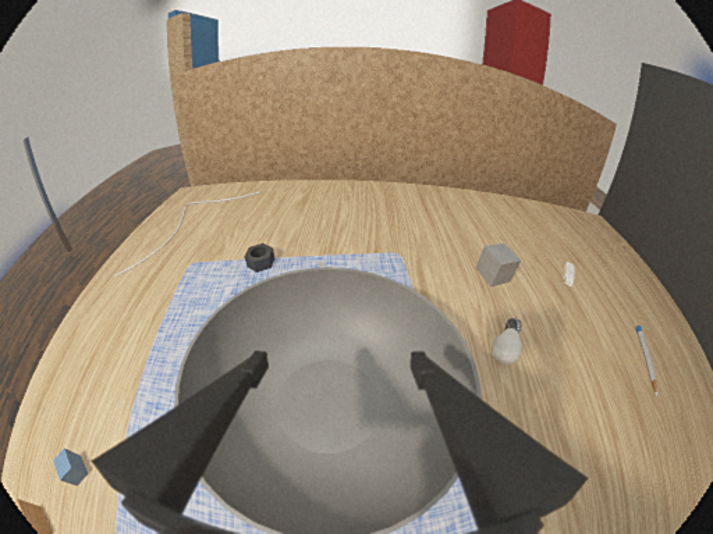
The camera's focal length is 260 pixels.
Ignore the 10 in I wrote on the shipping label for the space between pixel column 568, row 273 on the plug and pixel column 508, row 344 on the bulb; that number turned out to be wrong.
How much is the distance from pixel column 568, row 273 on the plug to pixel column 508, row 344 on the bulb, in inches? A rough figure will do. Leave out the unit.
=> 8
